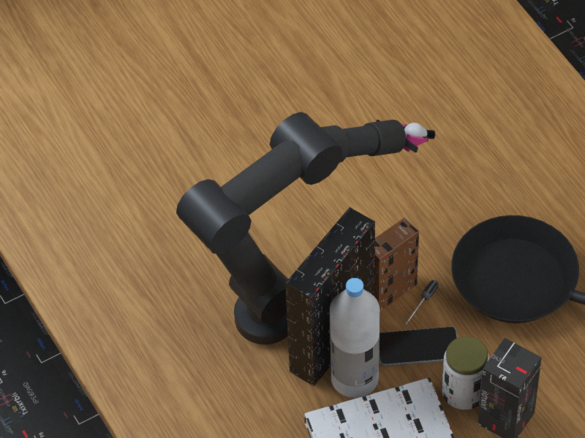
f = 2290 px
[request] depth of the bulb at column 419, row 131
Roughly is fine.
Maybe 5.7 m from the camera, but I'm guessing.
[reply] 4.2 m
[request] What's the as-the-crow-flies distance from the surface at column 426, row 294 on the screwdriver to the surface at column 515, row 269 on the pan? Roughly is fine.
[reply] 0.2 m
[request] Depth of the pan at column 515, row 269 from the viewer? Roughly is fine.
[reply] 4.3 m
